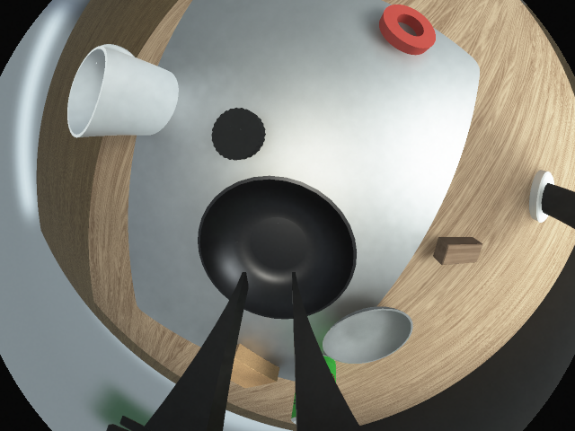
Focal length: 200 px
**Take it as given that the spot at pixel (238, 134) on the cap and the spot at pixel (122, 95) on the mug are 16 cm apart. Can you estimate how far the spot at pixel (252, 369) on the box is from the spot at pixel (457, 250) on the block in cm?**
47 cm

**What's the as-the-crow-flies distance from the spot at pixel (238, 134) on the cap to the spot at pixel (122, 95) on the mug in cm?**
Based on your figure, 16 cm.

